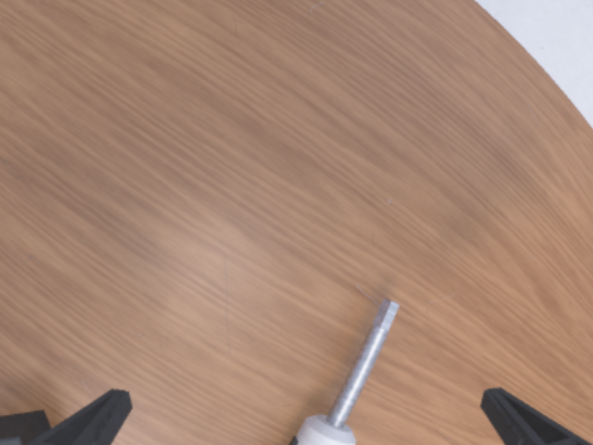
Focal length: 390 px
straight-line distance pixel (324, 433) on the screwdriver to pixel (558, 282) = 5.5 in
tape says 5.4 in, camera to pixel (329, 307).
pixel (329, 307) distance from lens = 5.4 in
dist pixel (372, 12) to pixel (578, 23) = 6.9 in
